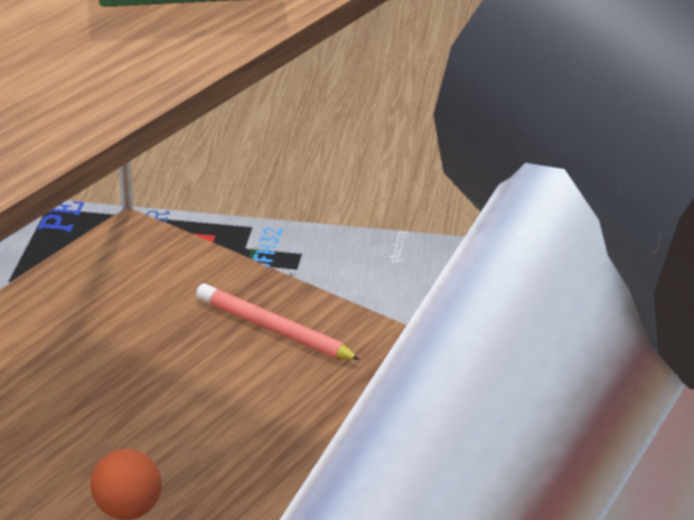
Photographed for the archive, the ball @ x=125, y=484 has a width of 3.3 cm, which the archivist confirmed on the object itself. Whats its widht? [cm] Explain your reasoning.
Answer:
Real size: about 3.3 cm (from the question)
Answer: 3.3 cm
